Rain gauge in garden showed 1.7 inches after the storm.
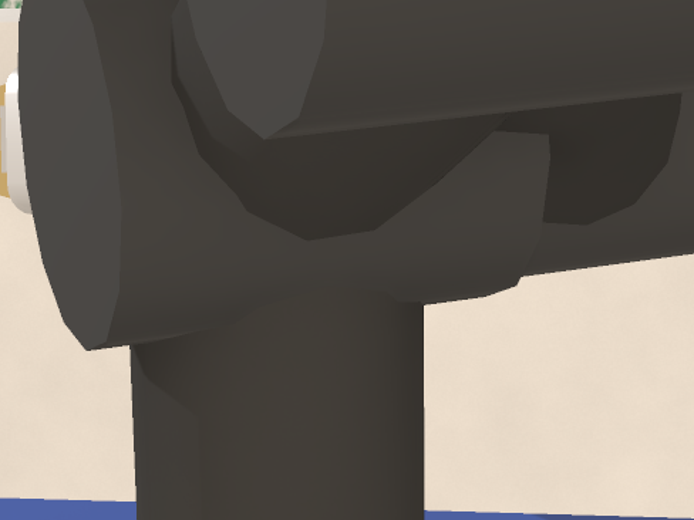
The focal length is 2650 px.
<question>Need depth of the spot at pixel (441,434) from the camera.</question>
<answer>36.5 inches, roughly.</answer>
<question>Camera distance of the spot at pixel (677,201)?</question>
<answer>Somewhere near 26.4 inches.</answer>
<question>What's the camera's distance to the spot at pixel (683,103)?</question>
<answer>26.1 inches from the camera.</answer>
